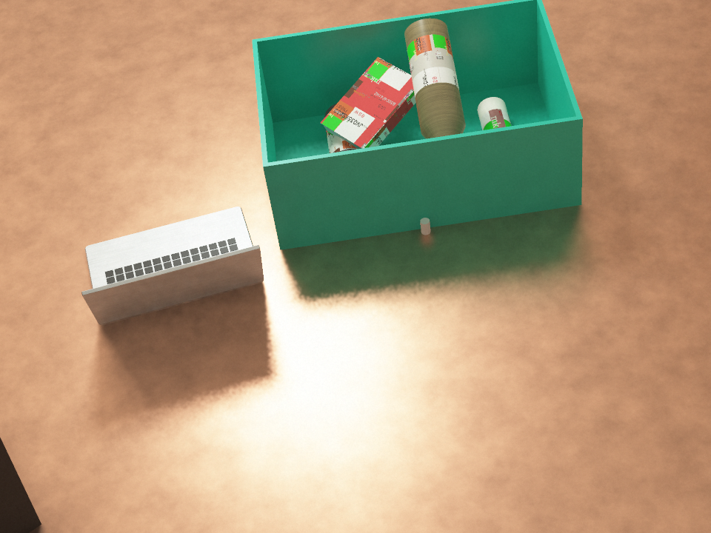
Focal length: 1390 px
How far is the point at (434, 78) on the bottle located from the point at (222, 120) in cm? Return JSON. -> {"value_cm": 56}
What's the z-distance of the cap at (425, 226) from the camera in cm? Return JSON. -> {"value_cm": 271}
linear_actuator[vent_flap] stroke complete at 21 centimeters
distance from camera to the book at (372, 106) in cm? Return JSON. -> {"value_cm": 282}
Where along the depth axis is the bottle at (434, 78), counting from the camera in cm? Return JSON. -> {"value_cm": 271}
